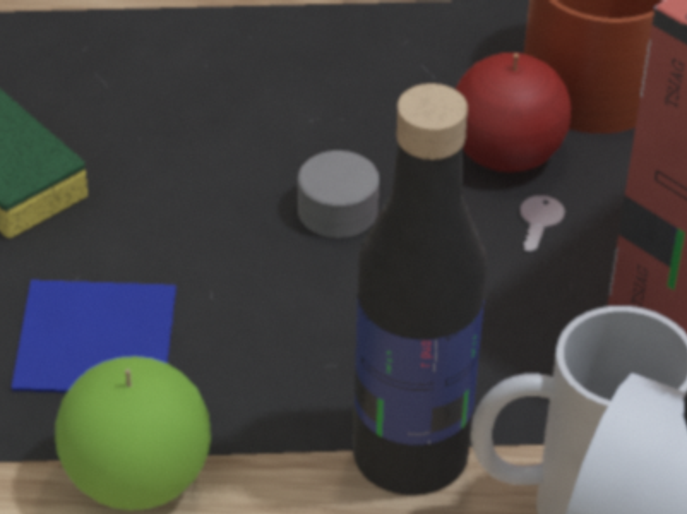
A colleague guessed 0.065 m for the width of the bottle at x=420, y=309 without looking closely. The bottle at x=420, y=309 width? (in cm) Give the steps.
Depth ≈ 99.3 cm
Opposite edges: (359, 287), (484, 292)
Size in pixels = √((484 - 359)² + (292 - 287)²) = 125 px
Focal length ≈ 2140 px
Physical size = depth · size in pixels / focal length = 99.3 · 125 / 2140 = 5.8 cm
